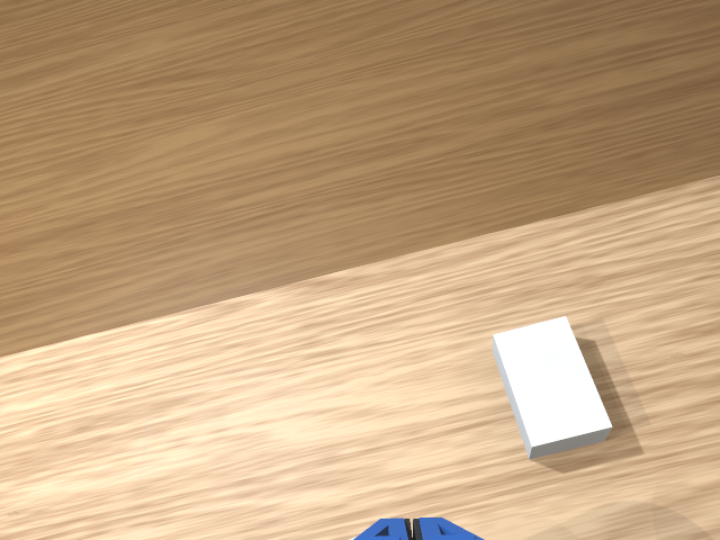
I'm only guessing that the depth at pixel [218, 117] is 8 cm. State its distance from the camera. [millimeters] approx. 499 millimeters
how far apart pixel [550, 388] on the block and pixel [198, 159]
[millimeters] approx. 305 millimeters
